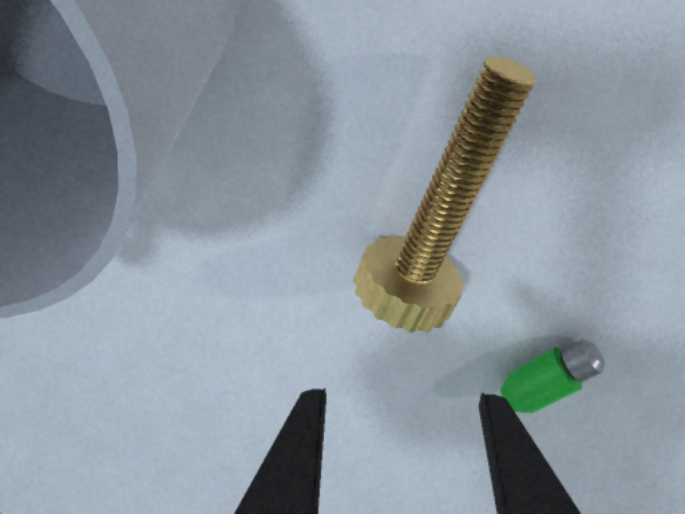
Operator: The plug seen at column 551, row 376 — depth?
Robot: 254 millimeters.
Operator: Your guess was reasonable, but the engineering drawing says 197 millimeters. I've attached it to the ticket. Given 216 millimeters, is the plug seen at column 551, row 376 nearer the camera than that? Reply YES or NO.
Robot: YES.
